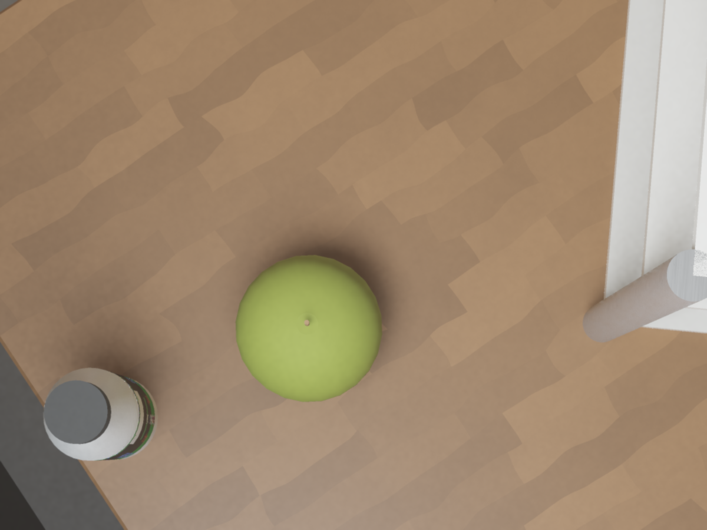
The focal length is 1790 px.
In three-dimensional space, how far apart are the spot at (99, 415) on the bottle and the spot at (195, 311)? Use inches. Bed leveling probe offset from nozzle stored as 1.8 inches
Roughly 6 inches
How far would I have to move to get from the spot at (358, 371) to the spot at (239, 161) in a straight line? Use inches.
Roughly 6 inches
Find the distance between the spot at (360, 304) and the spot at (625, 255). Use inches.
Roughly 6 inches
